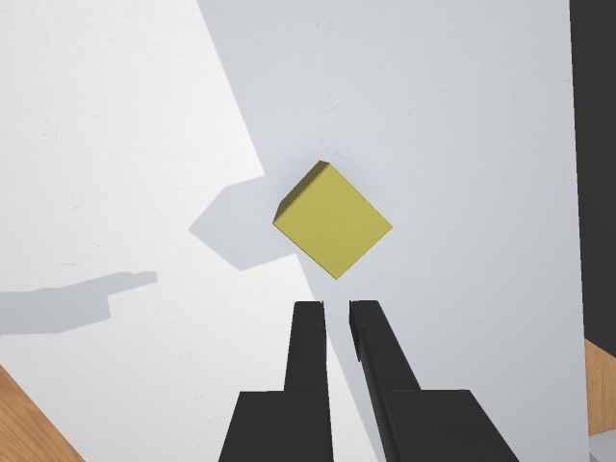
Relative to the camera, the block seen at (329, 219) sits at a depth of 18.1 centimetres.
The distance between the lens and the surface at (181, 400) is 32.8 centimetres.
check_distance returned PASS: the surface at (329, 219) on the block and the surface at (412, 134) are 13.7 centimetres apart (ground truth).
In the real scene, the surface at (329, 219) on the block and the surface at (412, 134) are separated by 13.7 centimetres, point to point.
